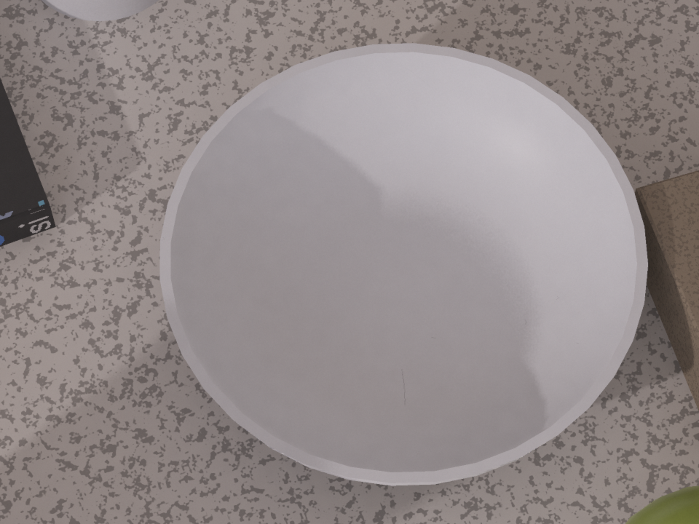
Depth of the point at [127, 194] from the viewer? 0.675m.
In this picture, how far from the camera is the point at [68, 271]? 0.664m.
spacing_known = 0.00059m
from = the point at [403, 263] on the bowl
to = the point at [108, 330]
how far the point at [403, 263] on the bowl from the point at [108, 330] About 0.087m, going by the photo. Is 0.00059m a typo?
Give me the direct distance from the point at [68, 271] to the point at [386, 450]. 0.111m.
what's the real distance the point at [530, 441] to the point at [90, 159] 0.166m.
